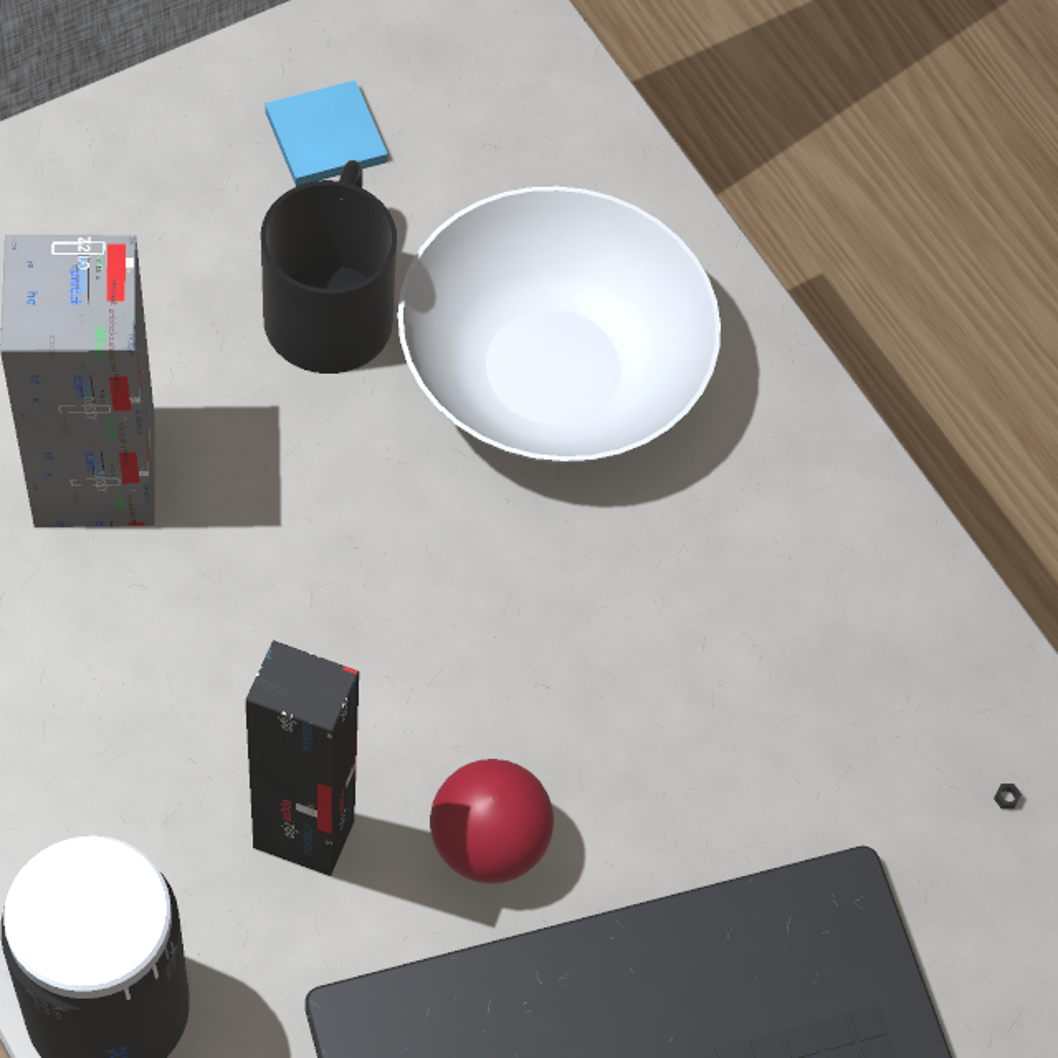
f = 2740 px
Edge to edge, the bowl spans 0.19m.
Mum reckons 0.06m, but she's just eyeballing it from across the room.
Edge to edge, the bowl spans 0.19m.
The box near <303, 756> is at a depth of 1.35m.
